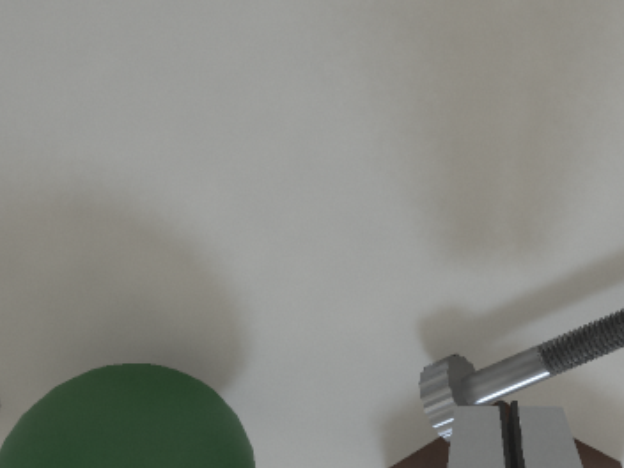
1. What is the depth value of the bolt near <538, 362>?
13.5 cm
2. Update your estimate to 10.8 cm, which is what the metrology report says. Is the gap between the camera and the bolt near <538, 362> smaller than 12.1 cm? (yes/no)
yes
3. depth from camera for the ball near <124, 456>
10.2 cm
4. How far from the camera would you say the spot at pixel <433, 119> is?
9 cm
